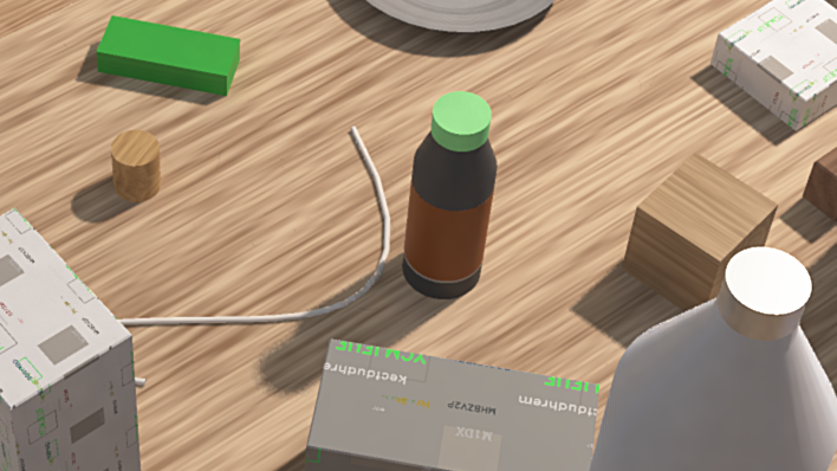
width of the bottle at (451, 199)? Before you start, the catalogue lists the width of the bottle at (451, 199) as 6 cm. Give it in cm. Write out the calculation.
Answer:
Actual span = 6.0 cm (your figure)
So the width is 6.0 cm.
